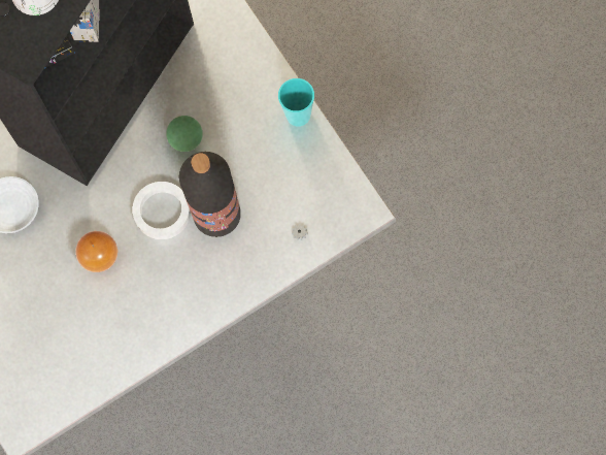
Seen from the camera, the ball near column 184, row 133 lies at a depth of 2.9 metres.
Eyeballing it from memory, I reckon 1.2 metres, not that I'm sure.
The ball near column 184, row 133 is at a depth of 2.9 metres.
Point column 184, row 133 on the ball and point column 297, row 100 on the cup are 0.2 metres apart.
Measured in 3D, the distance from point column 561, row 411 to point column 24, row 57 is 1.5 metres.
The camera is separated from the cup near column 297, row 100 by 3 metres.
